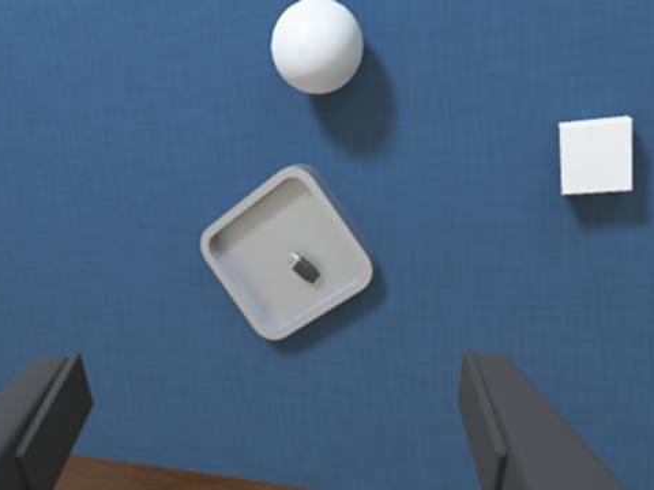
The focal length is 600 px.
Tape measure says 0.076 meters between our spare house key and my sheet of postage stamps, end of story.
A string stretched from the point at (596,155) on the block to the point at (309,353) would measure 0.248 meters.
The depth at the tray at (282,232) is 0.449 meters.
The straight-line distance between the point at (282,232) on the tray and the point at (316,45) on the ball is 0.147 meters.
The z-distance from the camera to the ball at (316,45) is 0.35 meters.
